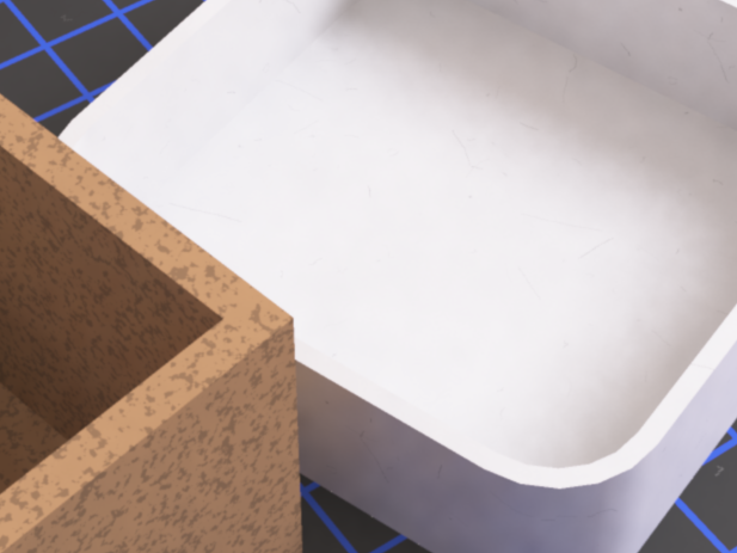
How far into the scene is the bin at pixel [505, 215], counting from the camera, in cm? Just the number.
64.3

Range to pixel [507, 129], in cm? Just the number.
66.6

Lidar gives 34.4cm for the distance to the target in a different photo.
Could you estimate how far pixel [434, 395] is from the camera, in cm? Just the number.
59.9

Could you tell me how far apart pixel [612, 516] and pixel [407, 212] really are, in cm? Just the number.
14.3

